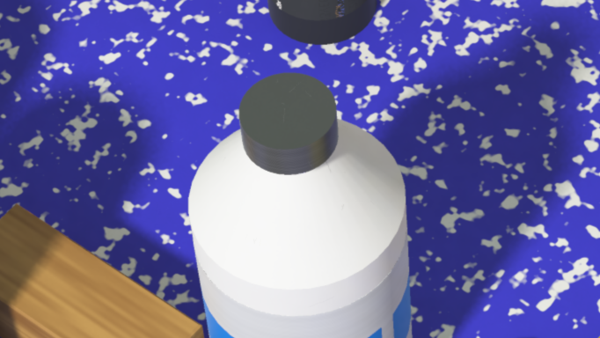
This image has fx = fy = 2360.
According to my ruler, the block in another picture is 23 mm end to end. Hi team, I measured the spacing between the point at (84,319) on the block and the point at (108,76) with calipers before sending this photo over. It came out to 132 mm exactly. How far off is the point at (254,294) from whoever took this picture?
708 mm
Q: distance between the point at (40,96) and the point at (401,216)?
214 mm
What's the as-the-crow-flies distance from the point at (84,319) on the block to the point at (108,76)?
132 mm
